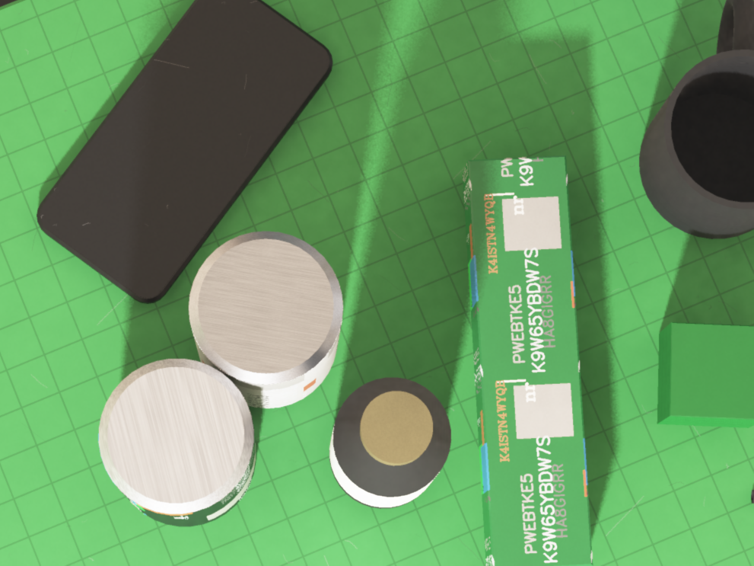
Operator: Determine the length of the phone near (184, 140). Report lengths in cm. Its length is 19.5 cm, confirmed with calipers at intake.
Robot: 19.5 cm end to end.
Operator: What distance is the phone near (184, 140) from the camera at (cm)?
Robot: Depth: 170.2 cm.
